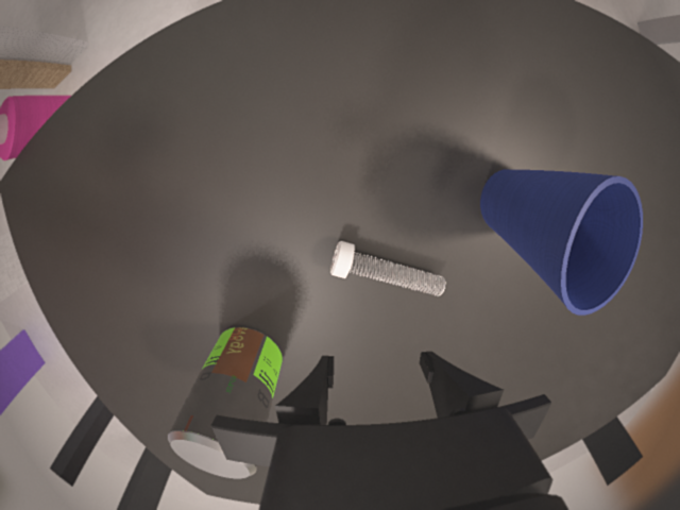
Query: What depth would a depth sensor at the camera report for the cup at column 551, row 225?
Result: 3.8 inches.
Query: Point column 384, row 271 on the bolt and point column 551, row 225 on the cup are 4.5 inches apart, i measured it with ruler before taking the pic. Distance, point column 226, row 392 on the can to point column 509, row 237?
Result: 8.3 inches.
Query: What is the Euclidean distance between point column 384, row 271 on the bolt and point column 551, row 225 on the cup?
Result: 4.5 inches.
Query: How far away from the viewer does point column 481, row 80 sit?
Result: 5.8 inches.
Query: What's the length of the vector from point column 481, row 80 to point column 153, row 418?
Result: 23.7 inches.
